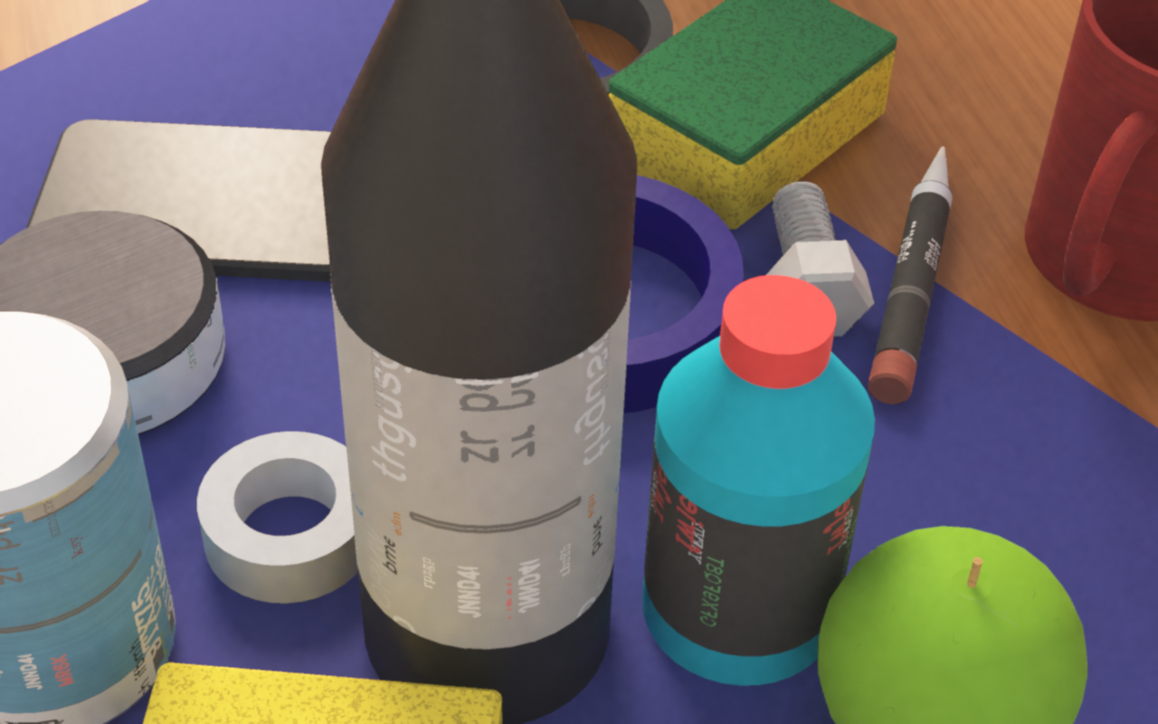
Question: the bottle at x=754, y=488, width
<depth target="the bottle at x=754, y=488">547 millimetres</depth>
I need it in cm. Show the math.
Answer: Distance = 54.7 cm, as given
Edges: (651, 470), (862, 489)
Apparent span = sqrt((862 - 651)^2 + (489 - 470)^2) = 212 px
Focal length ≈ 1950 px
Real span = distance * apparent span / focal length = 54.7 * 212 / 1950 = 5.9 cm
